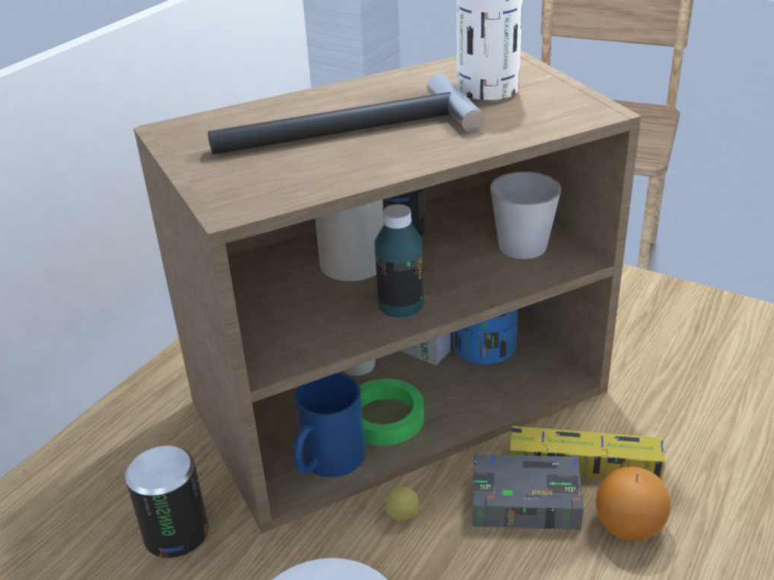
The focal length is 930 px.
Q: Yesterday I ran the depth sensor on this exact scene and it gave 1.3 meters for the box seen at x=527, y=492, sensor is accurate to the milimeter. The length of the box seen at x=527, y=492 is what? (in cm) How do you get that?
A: Depth ≈ 130.0 cm (your figure)
Endpoints: (473, 490), (581, 493)
Span in the image = √((581 - 473)² + (493 - 490)²) = 108 px
Physical span = depth × span in the image / focal length = 130.0 × 108 / 930 = 15.1 cm
